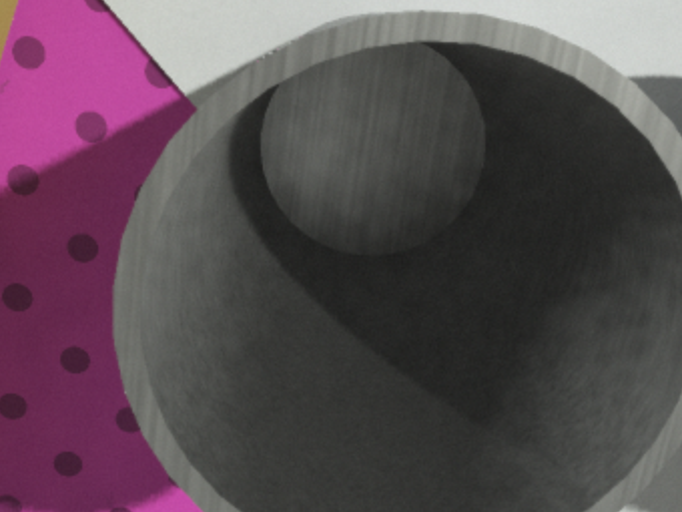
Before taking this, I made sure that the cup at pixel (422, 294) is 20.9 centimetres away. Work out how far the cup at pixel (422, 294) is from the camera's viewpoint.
20.9 centimetres
